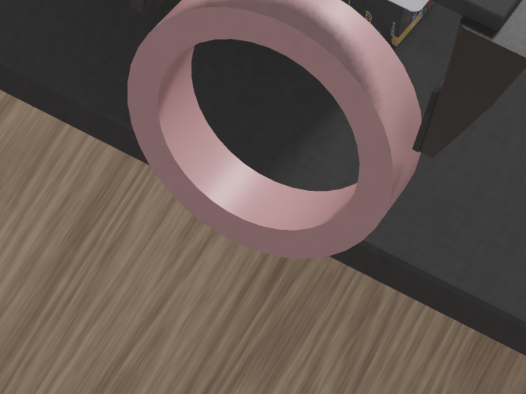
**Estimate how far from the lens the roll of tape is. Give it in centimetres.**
Around 63.1 centimeters.

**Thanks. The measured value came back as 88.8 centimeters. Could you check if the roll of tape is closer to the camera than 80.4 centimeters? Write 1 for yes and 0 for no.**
0

